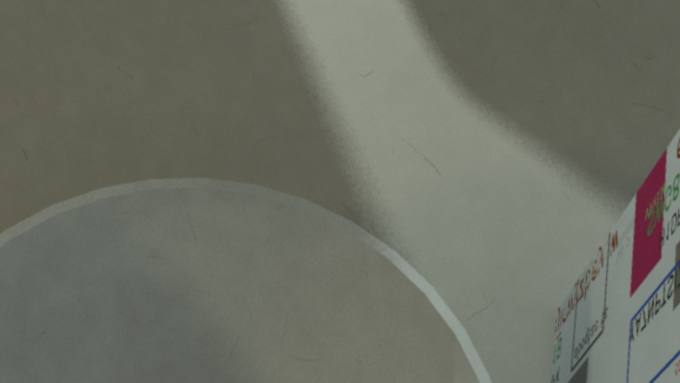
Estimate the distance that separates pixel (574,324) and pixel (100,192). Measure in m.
0.14 m.

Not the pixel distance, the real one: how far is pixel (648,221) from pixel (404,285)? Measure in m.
0.065 m.

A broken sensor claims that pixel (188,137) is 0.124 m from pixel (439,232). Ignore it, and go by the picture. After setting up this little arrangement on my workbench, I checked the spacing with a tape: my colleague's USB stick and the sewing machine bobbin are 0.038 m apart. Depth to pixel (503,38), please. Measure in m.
0.484 m.

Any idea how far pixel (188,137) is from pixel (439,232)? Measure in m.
0.084 m.

